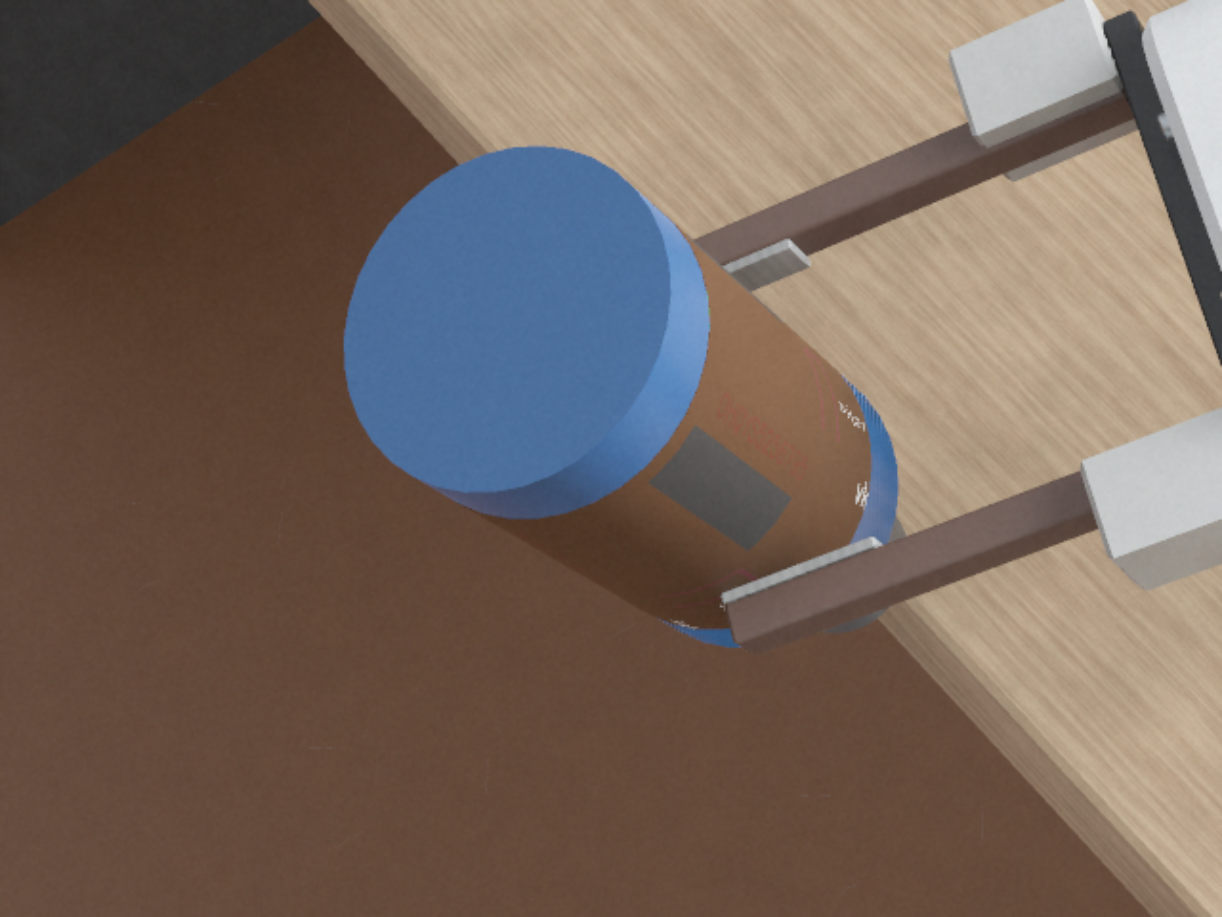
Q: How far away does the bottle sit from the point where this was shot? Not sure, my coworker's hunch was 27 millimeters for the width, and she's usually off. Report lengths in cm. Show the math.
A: Actual size: about 5.5 cm
Edge pixels: (510, 531), (736, 280)
Apparent size = sqrt((736 - 510)^2 + (531 - 280)^2) = 338 px
Focal length: about 2690 px
Distance = focal length * actual size / apparent size = 2690 * 5.5 / 338 = 43.8 cm
